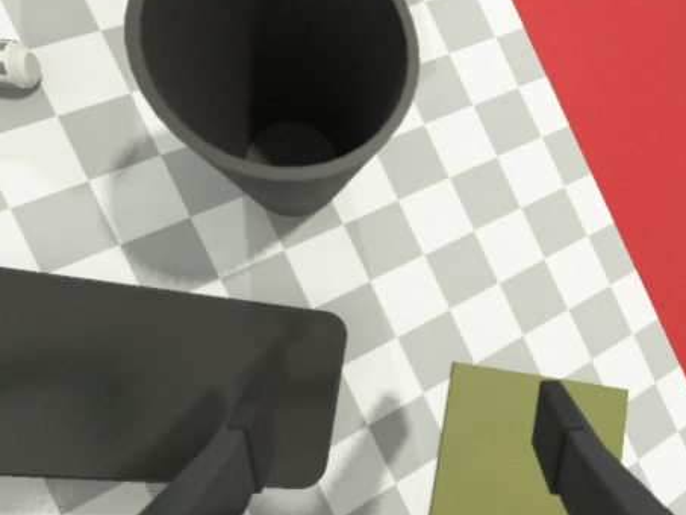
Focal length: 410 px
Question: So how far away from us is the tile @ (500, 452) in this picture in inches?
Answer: 7.5 in.

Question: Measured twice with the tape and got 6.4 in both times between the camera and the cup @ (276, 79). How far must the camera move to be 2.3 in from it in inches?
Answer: 4.1 in.

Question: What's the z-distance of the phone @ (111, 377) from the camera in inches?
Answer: 6.9 in.

